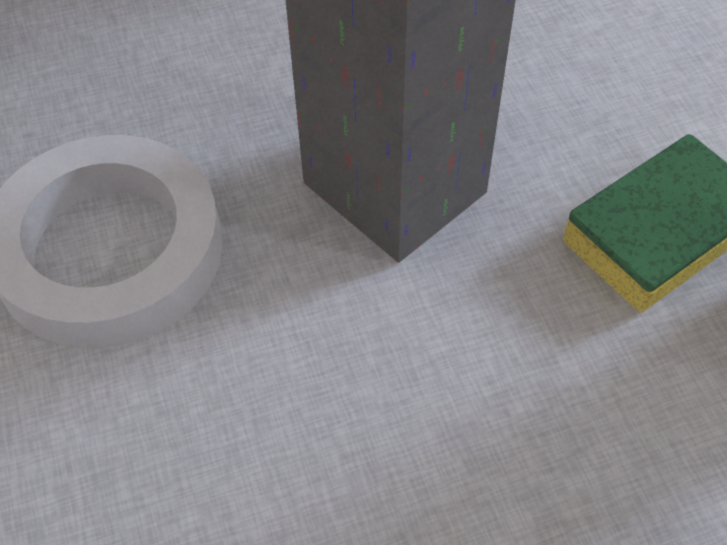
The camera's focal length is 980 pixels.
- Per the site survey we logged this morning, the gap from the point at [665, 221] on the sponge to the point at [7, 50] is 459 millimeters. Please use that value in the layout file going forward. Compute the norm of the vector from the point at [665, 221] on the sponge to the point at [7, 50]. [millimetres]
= 459
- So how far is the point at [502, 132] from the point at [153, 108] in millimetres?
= 233
